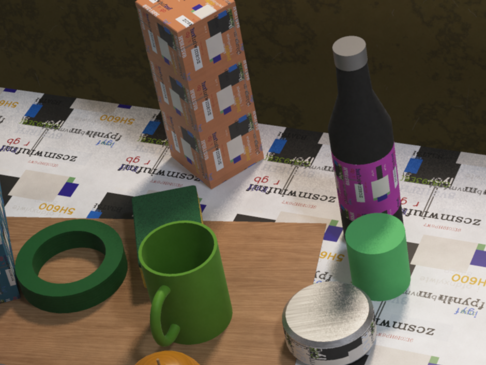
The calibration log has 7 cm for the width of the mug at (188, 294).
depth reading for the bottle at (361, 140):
144 cm
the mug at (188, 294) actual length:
11 cm
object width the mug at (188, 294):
7 cm
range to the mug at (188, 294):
144 cm
